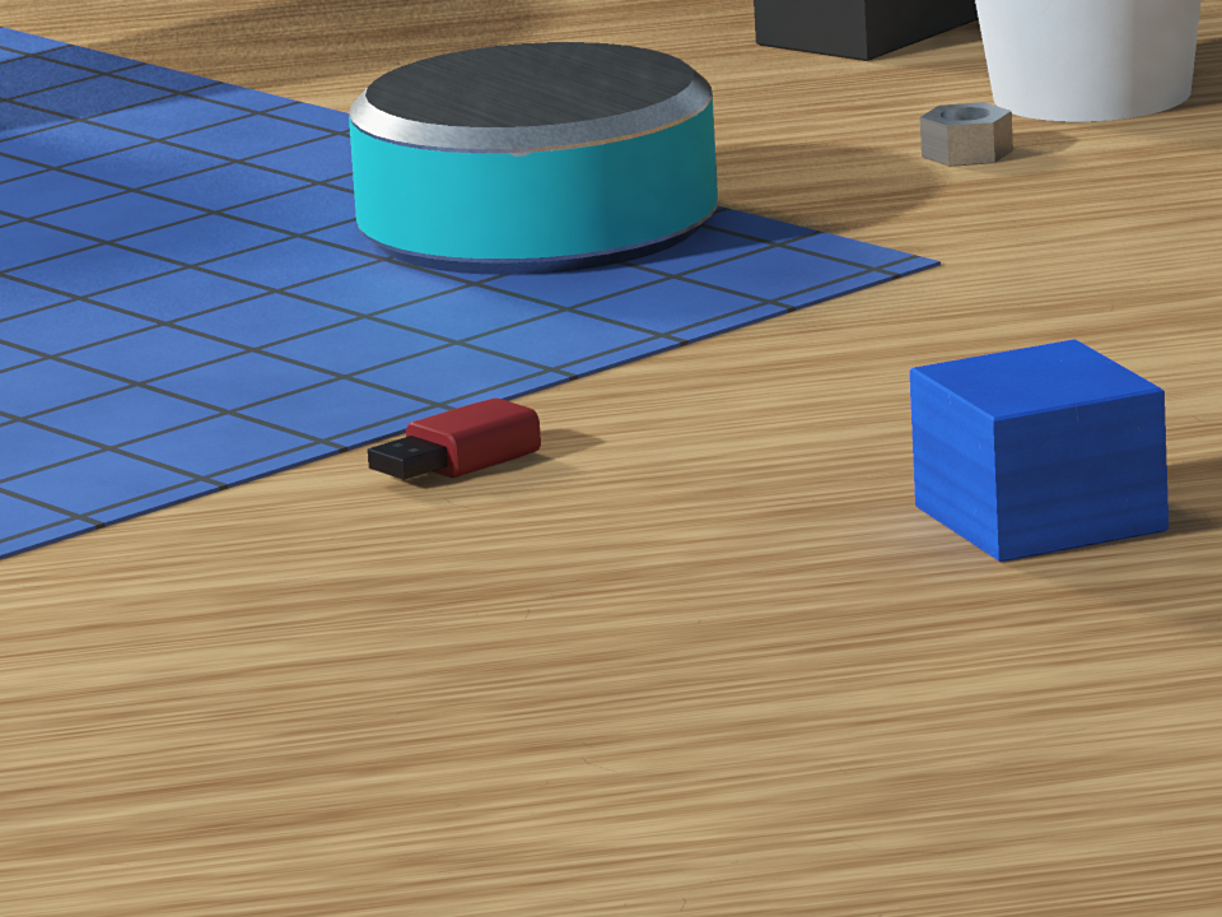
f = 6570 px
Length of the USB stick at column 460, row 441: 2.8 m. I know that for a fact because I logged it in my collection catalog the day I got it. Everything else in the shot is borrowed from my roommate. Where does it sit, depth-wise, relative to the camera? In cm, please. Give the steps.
2.8 m can't be right, so I'll go by the picture.
Real size ≈ 3.8 cm
Edge pixels: (370, 468), (537, 418)
Apparent size = √((537 − 370)² + (468 − 418)²) = 174 px
Distance = focal length × real size ÷ apparent size = 6570 × 3.8 ÷ 174 = 143.5 cm
